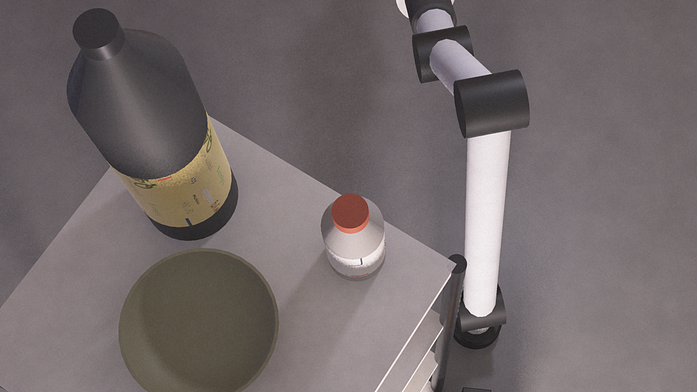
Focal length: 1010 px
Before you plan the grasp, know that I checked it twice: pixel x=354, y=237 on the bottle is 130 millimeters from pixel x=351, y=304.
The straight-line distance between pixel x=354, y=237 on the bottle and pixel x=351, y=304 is 130 millimeters.
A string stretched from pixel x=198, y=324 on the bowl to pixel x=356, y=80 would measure 1114 millimeters.
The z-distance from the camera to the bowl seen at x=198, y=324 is 1144 millimeters.
